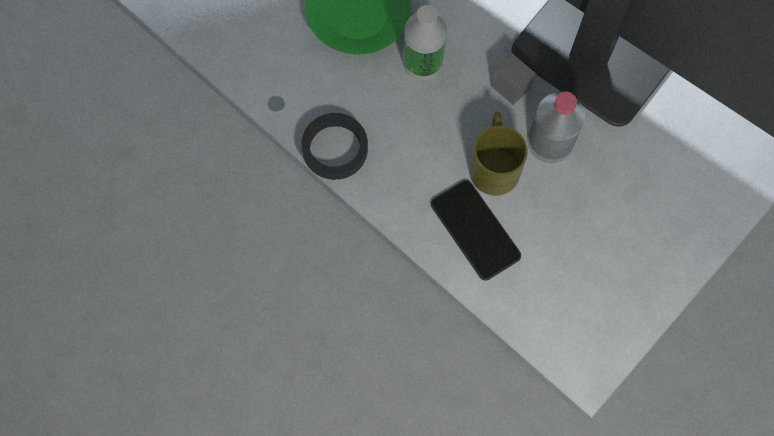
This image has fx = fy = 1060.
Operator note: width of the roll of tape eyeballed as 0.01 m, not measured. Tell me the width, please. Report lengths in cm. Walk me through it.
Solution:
Depth ≈ 157.2 cm
Edge pixels: (302, 146), (367, 146)
Span in the image = 367 − 302 = 65 px
Real span = depth × span in the image ÷ focal length = 157.2 × 65 ÷ 1060 = 9.6 cm
